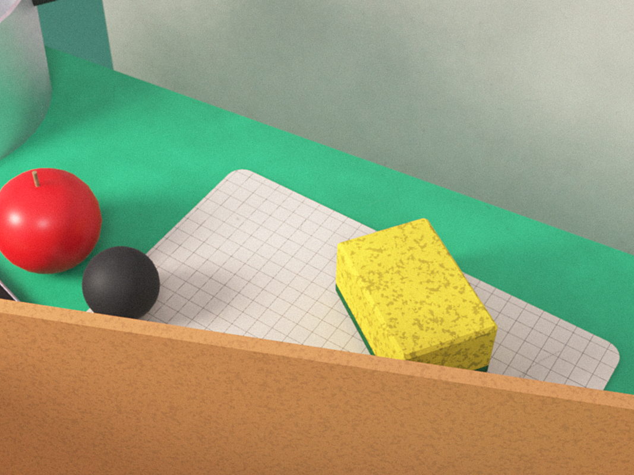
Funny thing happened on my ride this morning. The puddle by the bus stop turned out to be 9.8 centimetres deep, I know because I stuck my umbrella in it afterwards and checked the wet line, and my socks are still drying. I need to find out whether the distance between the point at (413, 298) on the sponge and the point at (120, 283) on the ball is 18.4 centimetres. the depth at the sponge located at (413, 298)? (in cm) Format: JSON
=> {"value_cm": 54.4}
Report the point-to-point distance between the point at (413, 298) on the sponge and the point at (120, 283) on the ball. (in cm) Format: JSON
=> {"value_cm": 15.7}
